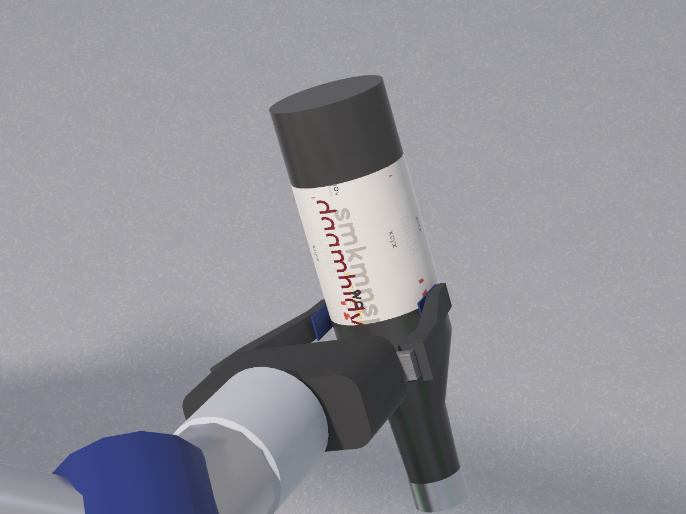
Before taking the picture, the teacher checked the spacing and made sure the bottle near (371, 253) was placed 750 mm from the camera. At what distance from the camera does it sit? It's 750 mm.
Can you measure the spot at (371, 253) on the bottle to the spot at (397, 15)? I get 1675 mm.
